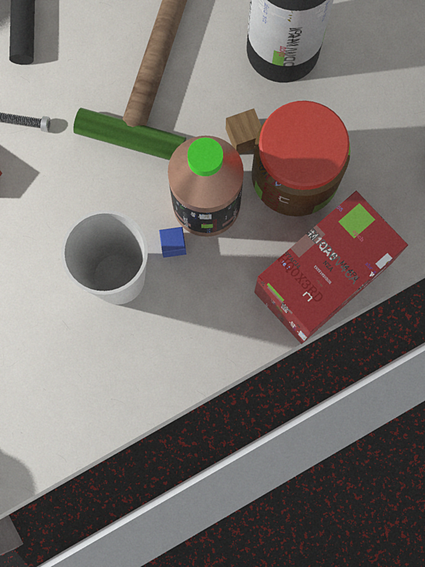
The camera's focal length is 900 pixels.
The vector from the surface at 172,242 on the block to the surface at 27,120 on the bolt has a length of 197 millimeters.
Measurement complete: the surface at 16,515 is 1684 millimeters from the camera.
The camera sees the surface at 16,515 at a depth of 1684 millimeters.
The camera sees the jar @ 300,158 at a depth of 806 millimeters.
